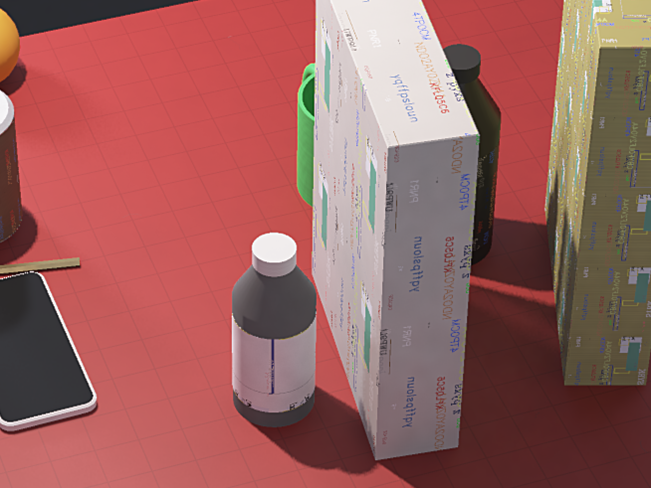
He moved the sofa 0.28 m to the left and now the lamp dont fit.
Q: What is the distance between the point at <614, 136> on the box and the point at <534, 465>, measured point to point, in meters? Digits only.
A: 0.25
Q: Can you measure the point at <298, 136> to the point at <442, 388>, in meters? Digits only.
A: 0.3
